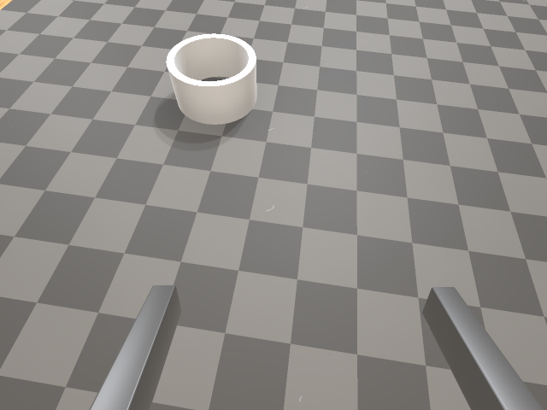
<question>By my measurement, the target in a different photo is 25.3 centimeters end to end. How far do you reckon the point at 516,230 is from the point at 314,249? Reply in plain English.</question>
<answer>The segment joining the point at 516,230 and the point at 314,249 has a length of 18.4 centimeters.</answer>
